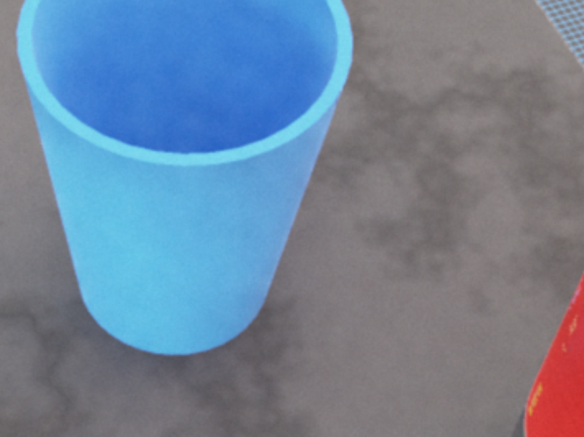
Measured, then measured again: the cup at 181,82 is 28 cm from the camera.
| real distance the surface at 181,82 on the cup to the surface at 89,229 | 4.1 cm |
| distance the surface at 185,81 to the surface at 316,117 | 5.3 cm |
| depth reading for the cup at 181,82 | 28 cm |
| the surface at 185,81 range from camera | 28 cm |
